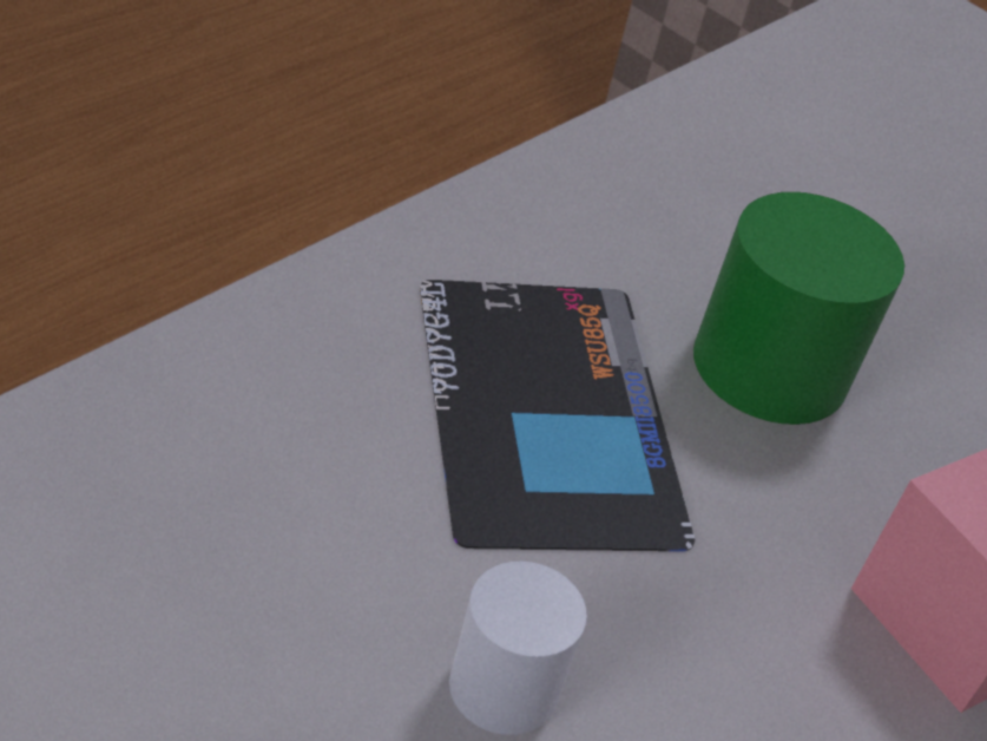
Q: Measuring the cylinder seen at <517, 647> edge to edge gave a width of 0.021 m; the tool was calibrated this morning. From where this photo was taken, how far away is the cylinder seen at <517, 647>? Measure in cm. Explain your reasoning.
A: Physical size = 2.1 cm, as given
Endpoints: (462, 630), (570, 666)
Size in the image = sqrt((570 - 462)^2 + (666 - 630)^2) = 114 px
Focal length: about 1500 px
Depth = focal length * physical size / size in the image = 1500 * 2.1 / 114 = 27.6 cm
